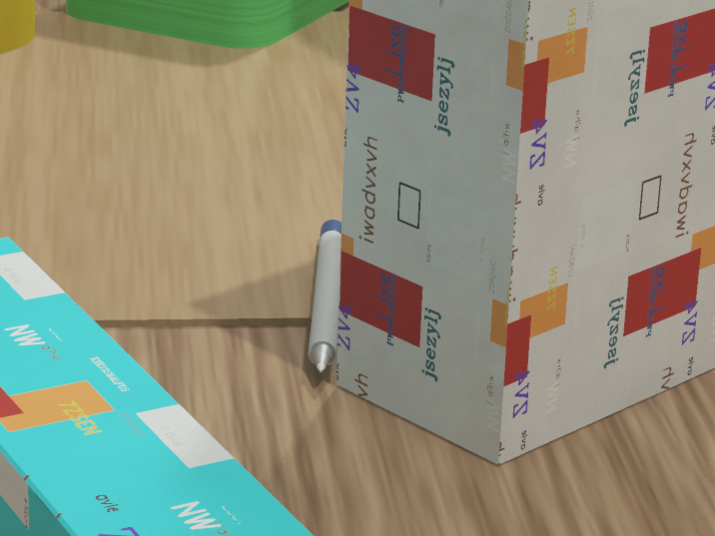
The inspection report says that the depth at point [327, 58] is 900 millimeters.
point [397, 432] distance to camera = 625 millimeters
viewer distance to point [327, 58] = 900 millimeters
